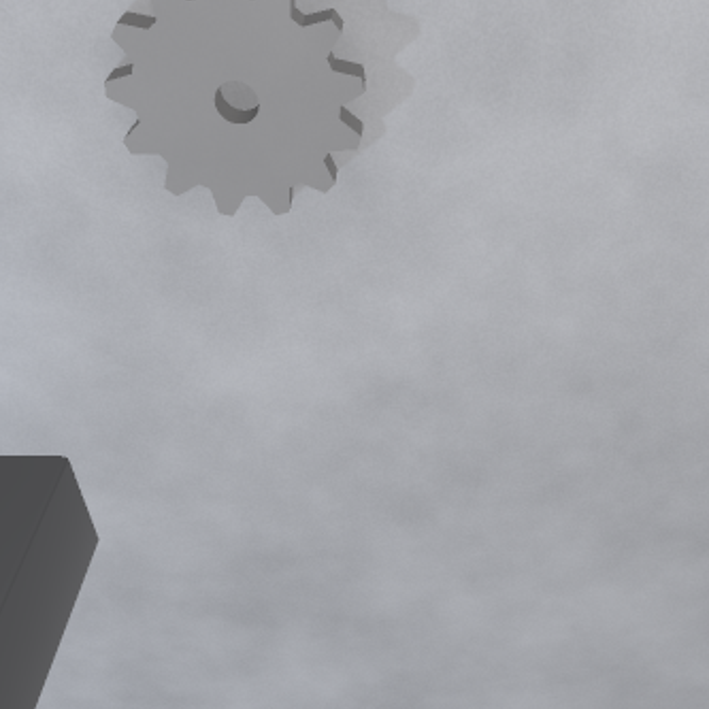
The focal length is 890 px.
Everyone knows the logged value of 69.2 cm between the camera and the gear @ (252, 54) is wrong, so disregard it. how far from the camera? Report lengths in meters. around 0.194 m
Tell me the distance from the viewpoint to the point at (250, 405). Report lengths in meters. around 0.263 m
